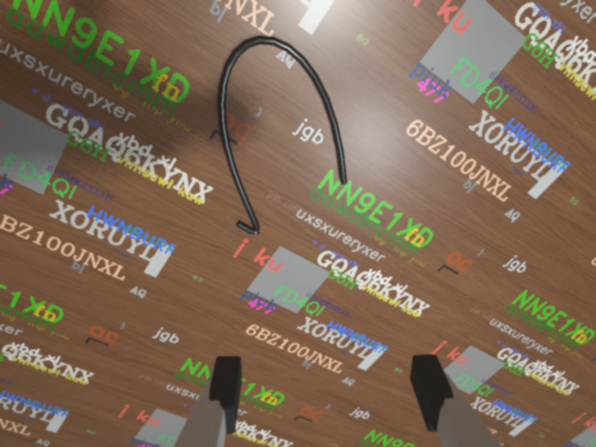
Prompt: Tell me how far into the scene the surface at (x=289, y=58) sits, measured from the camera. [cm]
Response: 34.4 centimetres

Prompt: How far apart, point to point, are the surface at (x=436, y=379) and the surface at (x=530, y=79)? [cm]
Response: 33.4 centimetres

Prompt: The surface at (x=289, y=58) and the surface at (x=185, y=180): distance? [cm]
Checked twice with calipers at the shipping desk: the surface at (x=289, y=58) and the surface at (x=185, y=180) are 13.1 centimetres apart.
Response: 13.1 centimetres

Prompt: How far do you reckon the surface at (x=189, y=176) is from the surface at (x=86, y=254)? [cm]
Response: 12.4 centimetres

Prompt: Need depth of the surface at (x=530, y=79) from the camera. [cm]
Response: 36.7 centimetres

